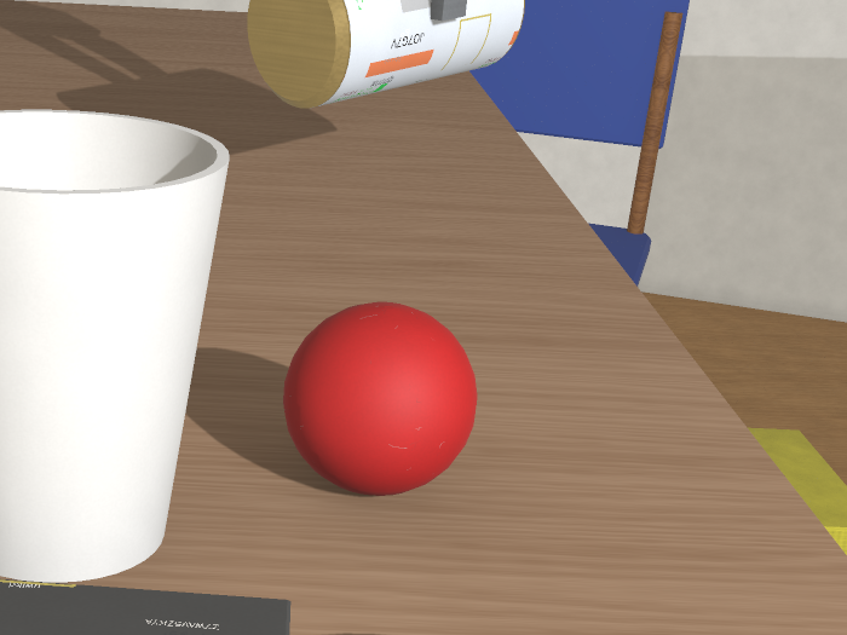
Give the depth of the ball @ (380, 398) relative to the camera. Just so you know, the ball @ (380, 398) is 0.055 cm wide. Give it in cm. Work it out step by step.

0.055 cm can't be right, so I'll go by the picture.
Real size ≈ 5.5 cm
Opposite edges: (283, 399), (476, 399)
Size in pixels = 476 - 283 = 193 px
Focal length ≈ 1460 px
Depth = focal length · real size / size in pixels = 1460 · 5.5 / 193 = 41.6 cm
